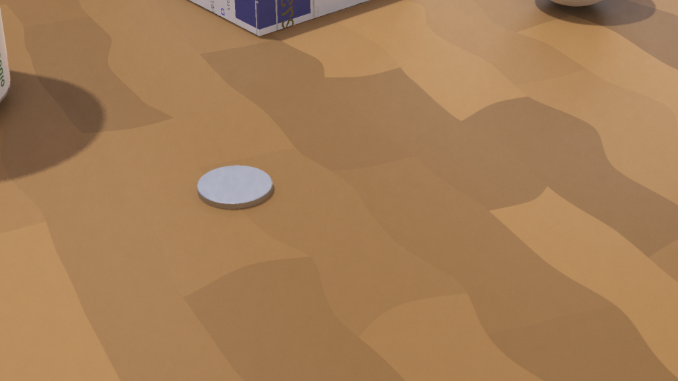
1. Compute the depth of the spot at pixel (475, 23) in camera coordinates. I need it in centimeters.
44.6
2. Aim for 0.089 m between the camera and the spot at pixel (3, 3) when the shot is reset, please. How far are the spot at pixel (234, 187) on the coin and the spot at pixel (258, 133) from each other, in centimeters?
3.5
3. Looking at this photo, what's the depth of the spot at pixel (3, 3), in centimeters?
46.5
